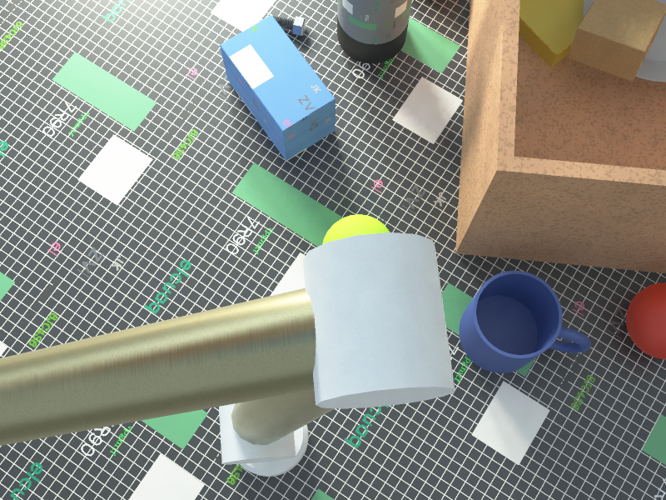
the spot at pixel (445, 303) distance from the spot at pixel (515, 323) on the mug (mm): 70
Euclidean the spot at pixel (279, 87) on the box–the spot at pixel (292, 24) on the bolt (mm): 123
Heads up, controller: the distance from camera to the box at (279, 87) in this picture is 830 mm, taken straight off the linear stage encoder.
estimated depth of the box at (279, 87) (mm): 830
